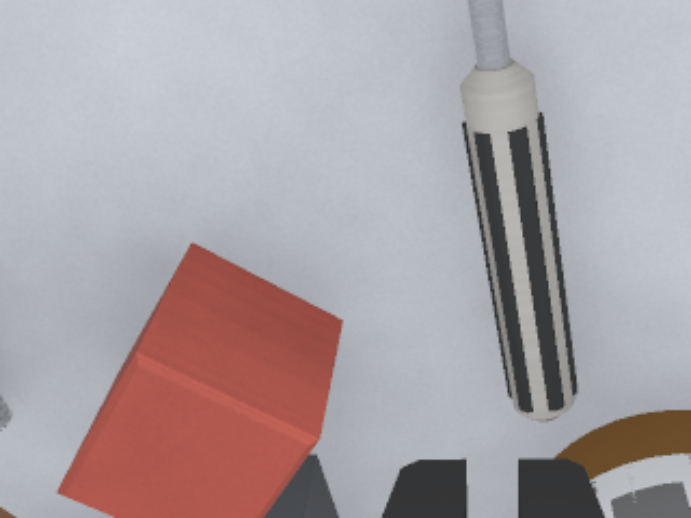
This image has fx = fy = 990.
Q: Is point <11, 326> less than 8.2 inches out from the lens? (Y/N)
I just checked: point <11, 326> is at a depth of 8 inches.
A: Y
